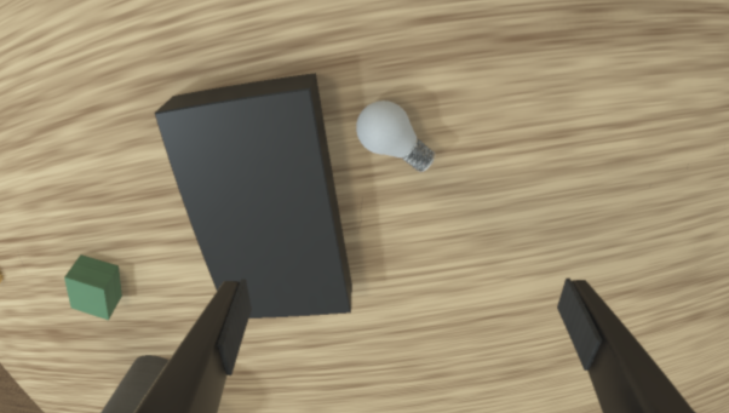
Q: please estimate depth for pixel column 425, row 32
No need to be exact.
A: Maybe 22 centimetres.
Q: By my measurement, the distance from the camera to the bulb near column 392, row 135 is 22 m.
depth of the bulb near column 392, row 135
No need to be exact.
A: That 22 m doesn't fit this picture. I'd estimate 22 centimetres.
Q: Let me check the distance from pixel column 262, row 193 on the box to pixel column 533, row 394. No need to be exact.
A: Estimated: 31 centimetres.
